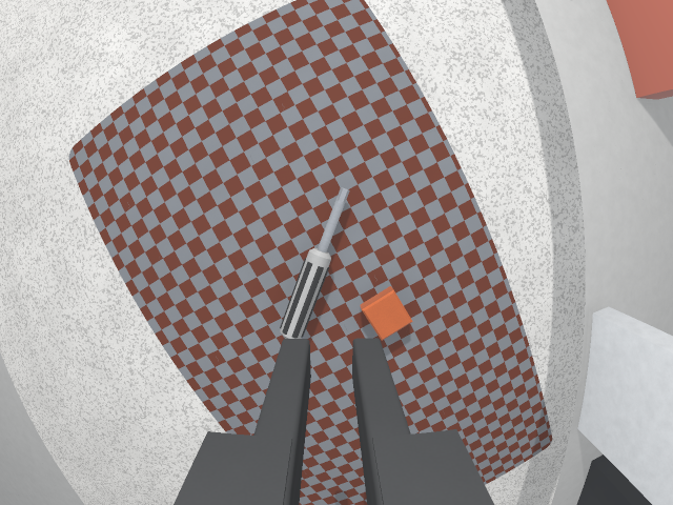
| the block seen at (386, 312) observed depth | 262 millimeters |
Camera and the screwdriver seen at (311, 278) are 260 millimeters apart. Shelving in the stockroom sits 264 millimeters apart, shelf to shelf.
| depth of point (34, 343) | 282 millimeters |
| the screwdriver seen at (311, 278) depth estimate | 260 millimeters |
